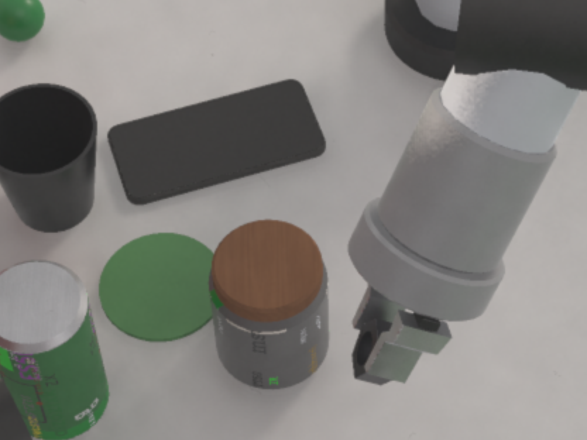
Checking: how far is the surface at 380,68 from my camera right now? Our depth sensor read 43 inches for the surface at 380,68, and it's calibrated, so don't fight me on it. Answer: 43 inches
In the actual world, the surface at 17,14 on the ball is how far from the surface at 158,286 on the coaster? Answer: 8.1 inches
